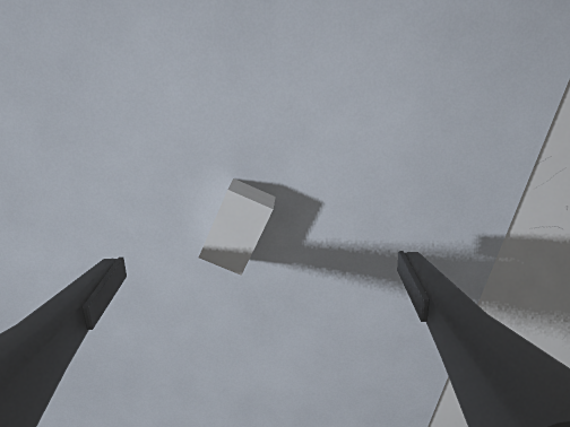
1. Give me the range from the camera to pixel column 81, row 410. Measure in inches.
8.9 in
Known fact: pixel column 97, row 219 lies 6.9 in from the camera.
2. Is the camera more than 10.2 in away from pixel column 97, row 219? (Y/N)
N
